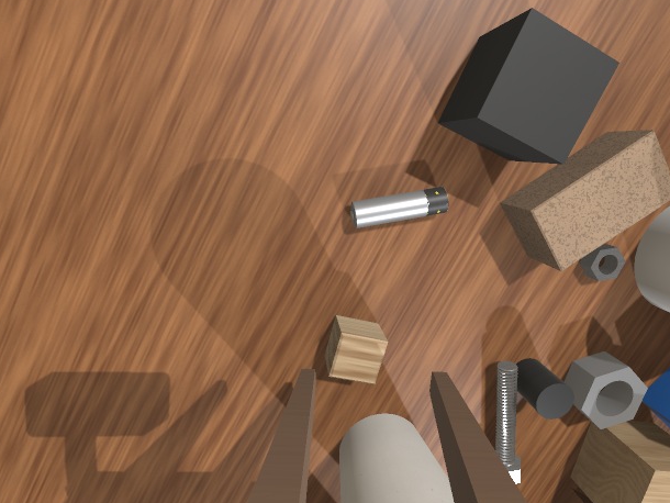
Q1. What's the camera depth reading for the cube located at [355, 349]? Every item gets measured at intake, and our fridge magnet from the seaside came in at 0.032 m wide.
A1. 0.22 m

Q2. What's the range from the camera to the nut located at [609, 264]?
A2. 0.251 m

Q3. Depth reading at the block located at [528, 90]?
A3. 0.176 m

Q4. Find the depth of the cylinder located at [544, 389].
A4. 0.237 m

